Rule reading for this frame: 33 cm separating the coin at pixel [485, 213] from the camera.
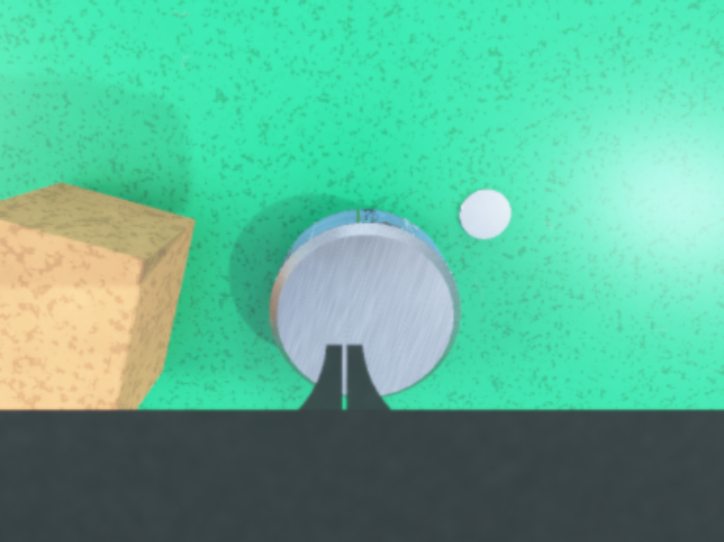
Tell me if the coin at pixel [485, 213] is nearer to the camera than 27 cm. No
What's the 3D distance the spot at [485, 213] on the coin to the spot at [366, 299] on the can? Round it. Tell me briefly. Straight line: 10 cm.
